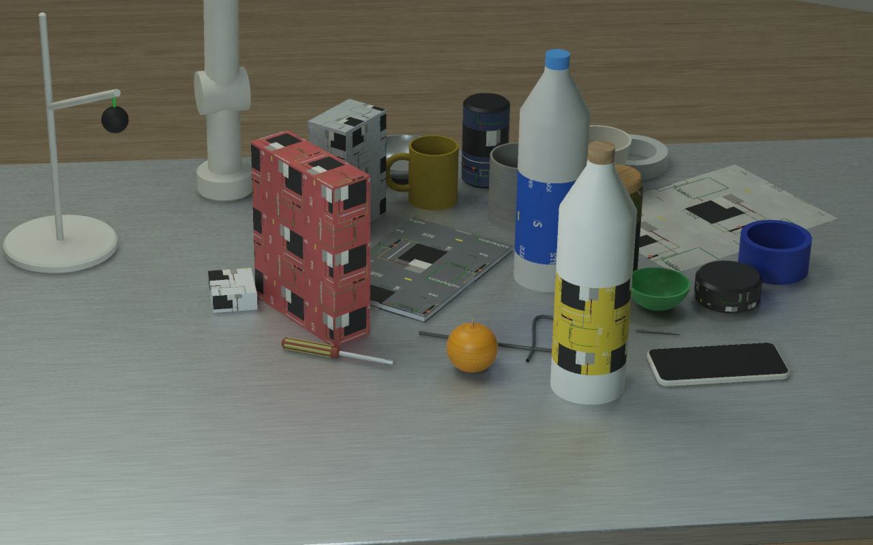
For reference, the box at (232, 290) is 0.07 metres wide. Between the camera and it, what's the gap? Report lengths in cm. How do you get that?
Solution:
True size = 7.0 cm (given)
Edge pixels: (209, 292), (255, 288)
Size in the image = sqrt((255 - 209)**2 + (292 - 288)**2) = 46 px
Focal length ~ 2040 px
Depth = focal length * true size / size in the image = 2040 * 7.0 / 46 = 310.4 cm
